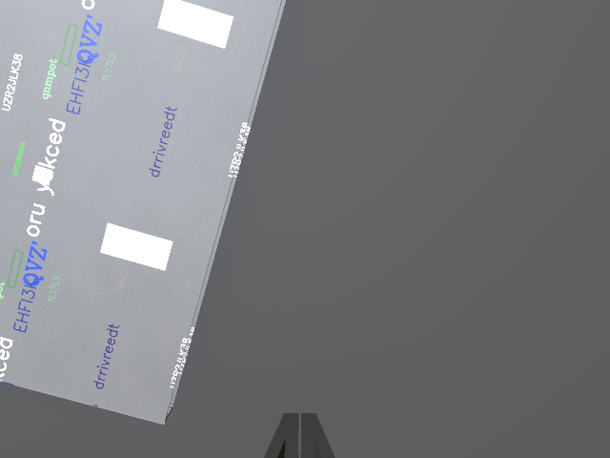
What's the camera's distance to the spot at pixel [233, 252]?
About 13.5 cm.

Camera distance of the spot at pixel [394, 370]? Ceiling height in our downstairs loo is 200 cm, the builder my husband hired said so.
The spot at pixel [394, 370] sits about 14 cm away.

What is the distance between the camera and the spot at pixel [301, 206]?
About 13.5 cm from the camera.

